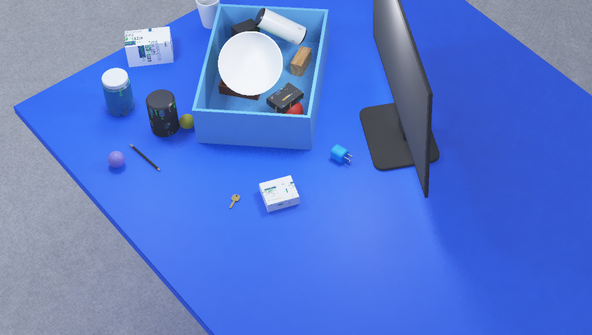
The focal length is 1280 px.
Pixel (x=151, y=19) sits 5 meters from the camera.
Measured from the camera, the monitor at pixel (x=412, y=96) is 3 meters away.
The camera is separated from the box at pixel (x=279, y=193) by 3.2 meters.
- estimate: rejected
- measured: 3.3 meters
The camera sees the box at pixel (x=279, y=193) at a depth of 3.3 meters.
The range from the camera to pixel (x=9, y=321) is 4.3 meters.
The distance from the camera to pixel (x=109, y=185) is 3.4 meters.
